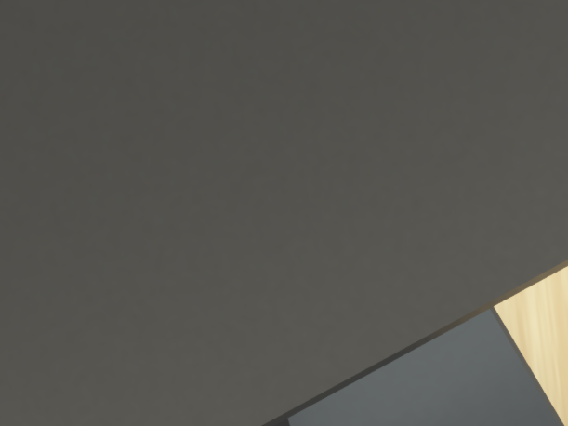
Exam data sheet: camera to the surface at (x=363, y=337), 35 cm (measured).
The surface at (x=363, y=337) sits 35 cm from the camera.
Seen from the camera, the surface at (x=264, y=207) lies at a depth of 25 cm.
